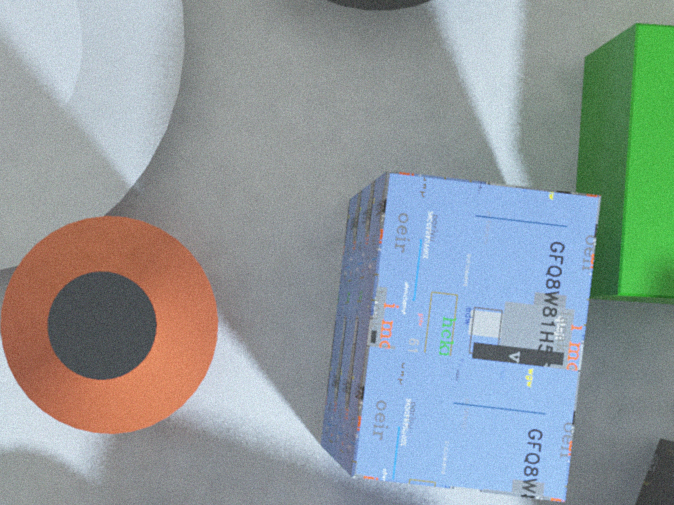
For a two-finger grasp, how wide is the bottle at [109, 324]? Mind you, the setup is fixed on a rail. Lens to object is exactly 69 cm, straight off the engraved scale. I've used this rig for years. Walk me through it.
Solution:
Distance = 69.0 cm, as given
Edge pixels: (12, 373), (206, 276)
Apparent size = √((206 - 12)² + (373 - 276)²) = 217 px
Focal length ≈ 2210 px
Physical size = distance · apparent size / focal length = 69.0 · 217 / 2210 = 6.8 cm
